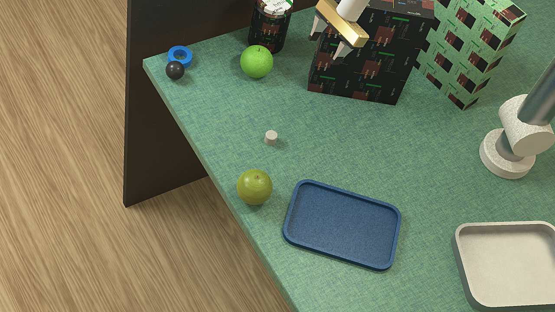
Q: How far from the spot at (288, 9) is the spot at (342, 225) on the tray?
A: 0.5 metres
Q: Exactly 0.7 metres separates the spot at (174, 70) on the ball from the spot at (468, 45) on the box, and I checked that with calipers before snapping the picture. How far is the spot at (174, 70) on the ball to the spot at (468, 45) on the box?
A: 0.7 metres
